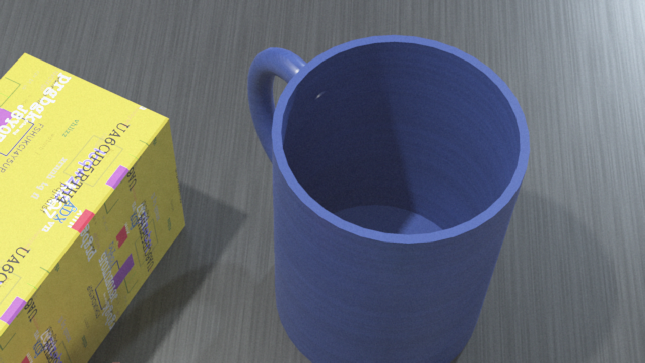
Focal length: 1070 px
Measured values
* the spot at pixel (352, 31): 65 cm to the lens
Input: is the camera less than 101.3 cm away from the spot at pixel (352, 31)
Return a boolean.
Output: true
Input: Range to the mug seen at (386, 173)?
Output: 54.8 cm
